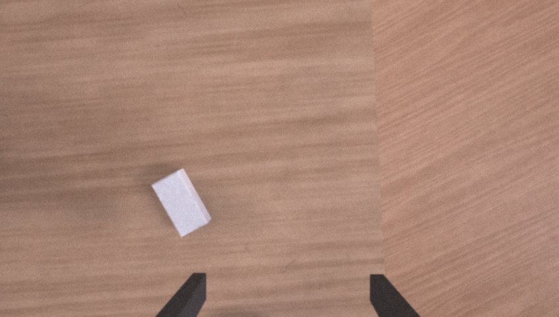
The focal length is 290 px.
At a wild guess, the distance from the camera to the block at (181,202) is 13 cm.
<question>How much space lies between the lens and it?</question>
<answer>About 17.6 cm.</answer>
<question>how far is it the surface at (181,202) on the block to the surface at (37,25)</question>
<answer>About 13.9 cm, straight-line.</answer>
